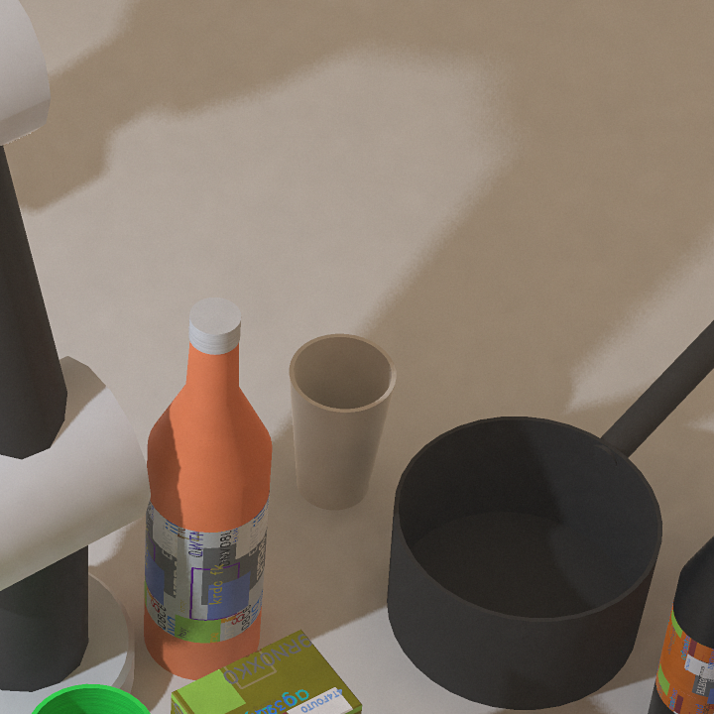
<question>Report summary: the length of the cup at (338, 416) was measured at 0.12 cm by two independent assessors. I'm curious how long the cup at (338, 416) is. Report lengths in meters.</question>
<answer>That 0.12 cm doesn't fit this picture. I'd estimate 0.12 m.</answer>
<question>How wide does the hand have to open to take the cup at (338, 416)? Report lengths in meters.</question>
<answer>About 0.06 m</answer>
